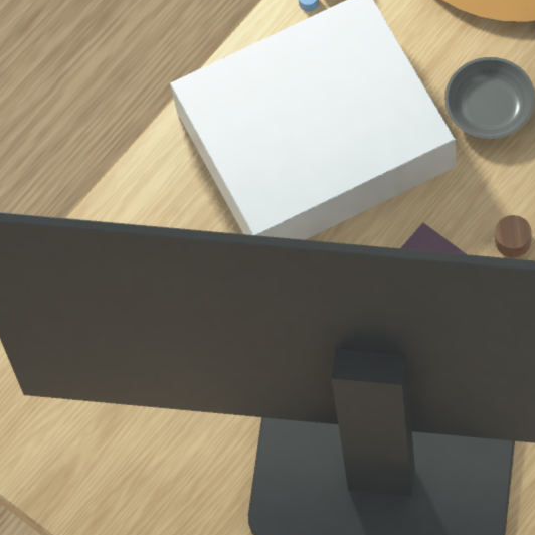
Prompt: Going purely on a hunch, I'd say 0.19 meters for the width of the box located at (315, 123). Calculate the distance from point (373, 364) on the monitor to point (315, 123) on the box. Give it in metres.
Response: 0.39

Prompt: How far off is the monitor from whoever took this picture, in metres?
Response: 2.33

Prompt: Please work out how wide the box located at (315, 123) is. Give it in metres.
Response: 0.2

